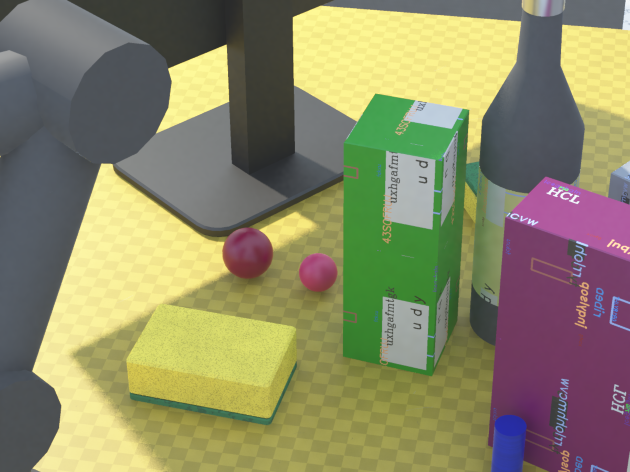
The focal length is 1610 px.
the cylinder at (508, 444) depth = 44.3 in
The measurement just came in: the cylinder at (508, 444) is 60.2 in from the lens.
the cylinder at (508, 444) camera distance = 60.2 in
